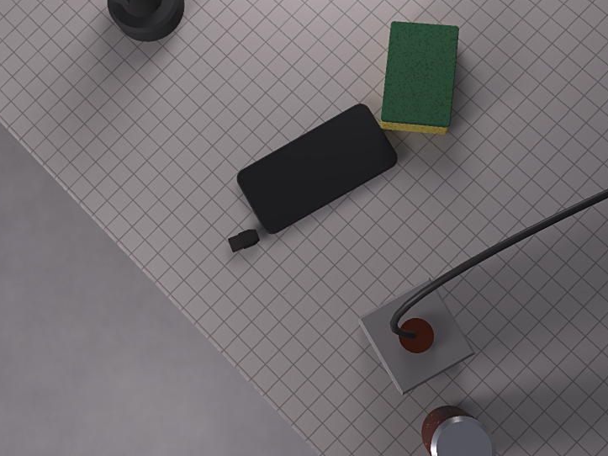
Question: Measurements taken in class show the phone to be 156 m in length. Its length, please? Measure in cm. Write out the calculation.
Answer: 156 m can't be right, so I'll go by the picture.
Depth ~ 89.3 cm
Opposite edges: (251, 206), (381, 131)
Span in pixels = sqrt((381 - 251)**2 + (206 - 131)**2) = 150 px
Focal length ~ 860 px
Actual span = depth * span in pixels / focal length = 89.3 * 150 / 860 = 15.6 cm
